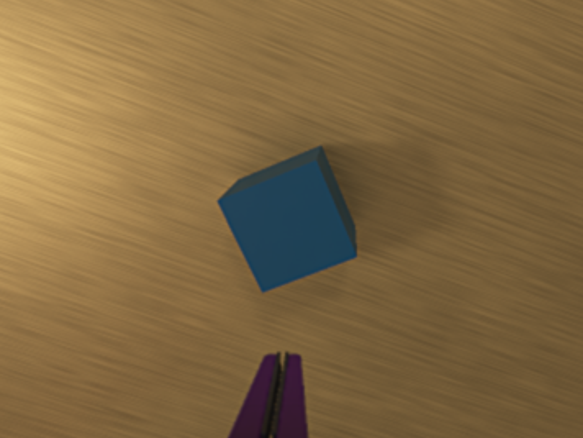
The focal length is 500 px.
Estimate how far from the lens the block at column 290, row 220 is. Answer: 20.5 centimeters
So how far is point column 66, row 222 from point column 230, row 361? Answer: 11.2 centimeters
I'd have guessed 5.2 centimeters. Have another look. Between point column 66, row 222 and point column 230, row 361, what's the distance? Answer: 11.2 centimeters
